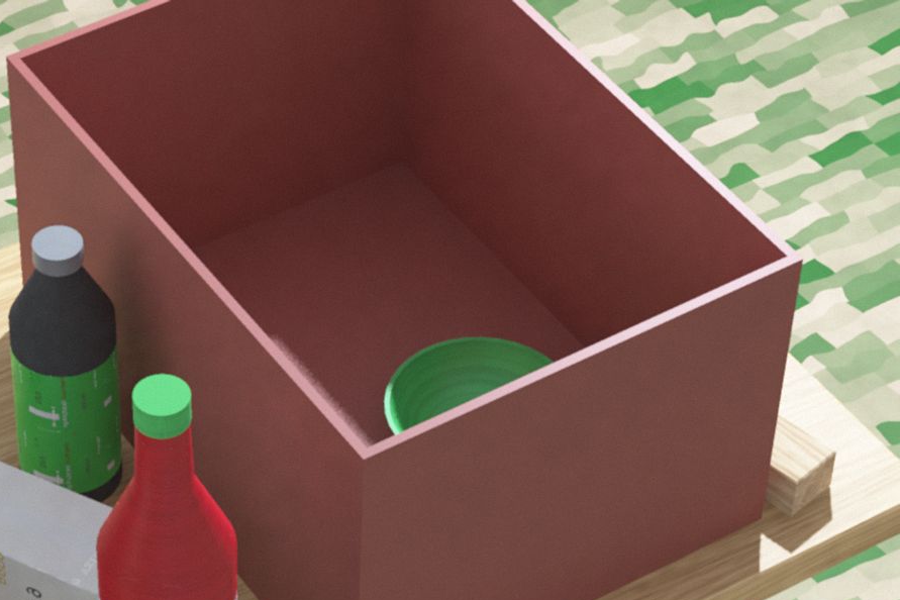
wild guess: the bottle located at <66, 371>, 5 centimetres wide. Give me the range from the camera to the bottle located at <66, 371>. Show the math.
Physical size ≈ 6.3 cm
Edges: (12, 367), (117, 362)
Apparent size = √((117 − 12)² + (367 − 362)²) = 105 px
Focal length ≈ 3300 px
Distance from the camera = focal length × physical size ÷ apparent size = 3300 × 6.3 ÷ 105 = 198.0 cm
